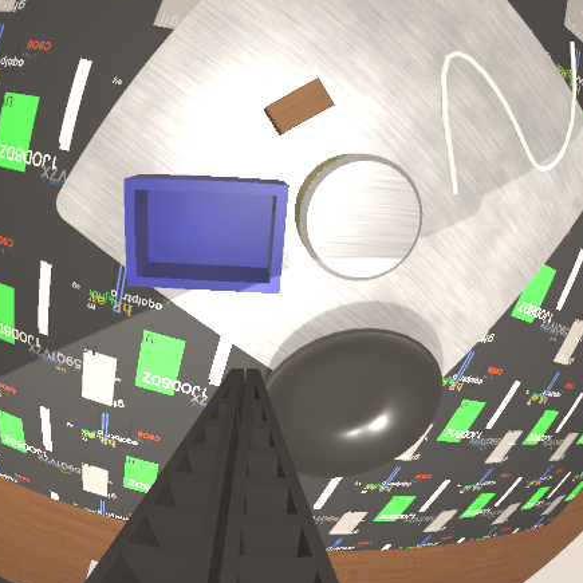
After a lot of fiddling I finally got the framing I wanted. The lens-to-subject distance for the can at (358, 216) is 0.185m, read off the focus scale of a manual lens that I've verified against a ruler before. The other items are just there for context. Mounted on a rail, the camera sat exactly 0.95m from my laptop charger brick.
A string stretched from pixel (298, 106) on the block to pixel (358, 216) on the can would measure 0.064m.
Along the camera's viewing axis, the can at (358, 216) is 0.185m out.
